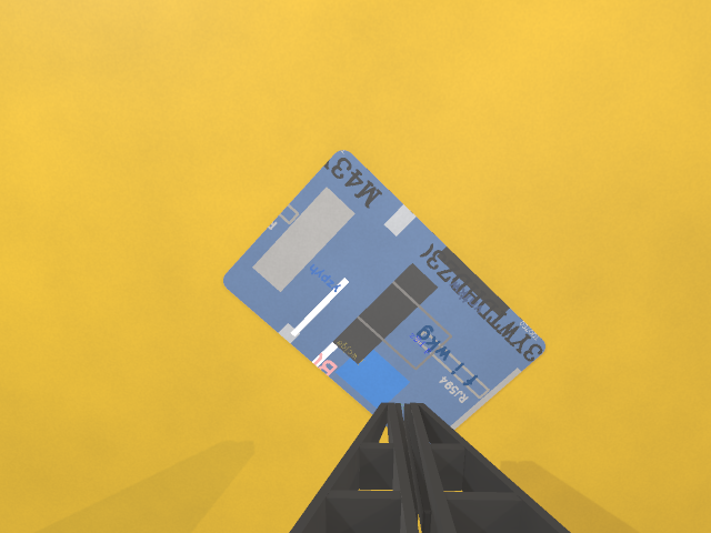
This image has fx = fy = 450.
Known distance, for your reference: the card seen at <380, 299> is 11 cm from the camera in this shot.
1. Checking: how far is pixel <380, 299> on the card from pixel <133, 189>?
~6.3 cm.
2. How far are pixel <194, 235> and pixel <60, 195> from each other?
~3.2 cm.
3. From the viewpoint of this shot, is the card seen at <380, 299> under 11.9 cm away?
Yes.
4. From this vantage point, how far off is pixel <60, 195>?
~10.6 cm.
